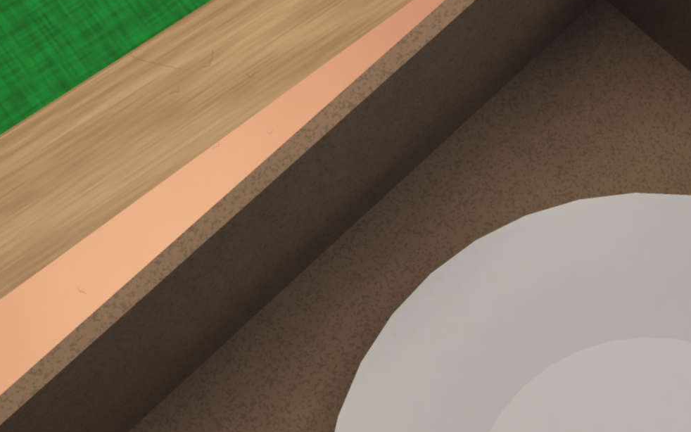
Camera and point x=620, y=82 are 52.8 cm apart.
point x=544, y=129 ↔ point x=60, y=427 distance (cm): 22
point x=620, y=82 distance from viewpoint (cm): 52.8
